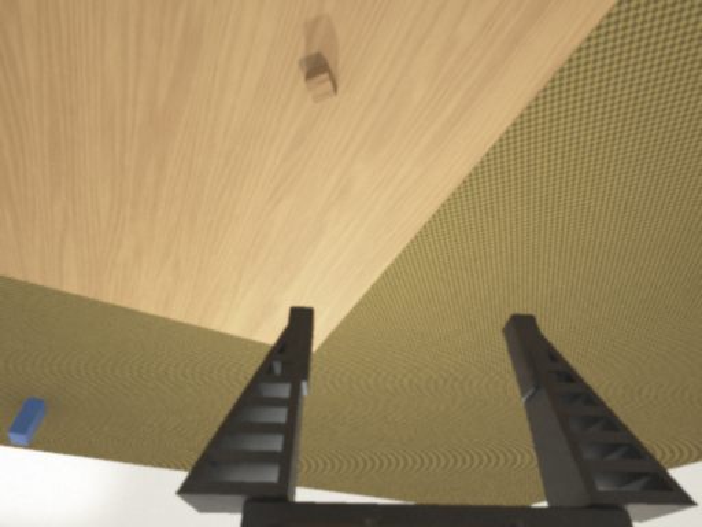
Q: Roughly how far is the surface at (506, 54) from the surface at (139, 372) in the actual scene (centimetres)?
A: ~264.1 centimeters.
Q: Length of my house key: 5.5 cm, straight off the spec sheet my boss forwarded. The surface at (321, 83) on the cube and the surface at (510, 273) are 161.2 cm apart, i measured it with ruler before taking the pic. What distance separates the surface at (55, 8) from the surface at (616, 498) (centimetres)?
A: ~47.4 centimeters.
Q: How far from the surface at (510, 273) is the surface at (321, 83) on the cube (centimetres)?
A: 161.2 centimeters.
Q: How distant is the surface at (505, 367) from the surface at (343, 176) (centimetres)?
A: ~229.1 centimeters.
